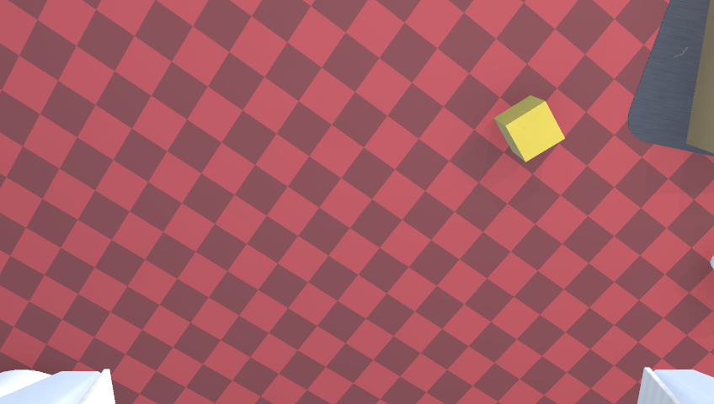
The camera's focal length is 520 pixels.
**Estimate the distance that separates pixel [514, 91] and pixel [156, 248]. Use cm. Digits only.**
24

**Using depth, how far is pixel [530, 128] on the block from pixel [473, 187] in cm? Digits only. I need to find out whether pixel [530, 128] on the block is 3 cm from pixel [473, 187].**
5

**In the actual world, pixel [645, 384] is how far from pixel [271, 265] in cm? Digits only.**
28

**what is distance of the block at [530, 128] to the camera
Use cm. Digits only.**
28

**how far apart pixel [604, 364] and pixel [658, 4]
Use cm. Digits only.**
23

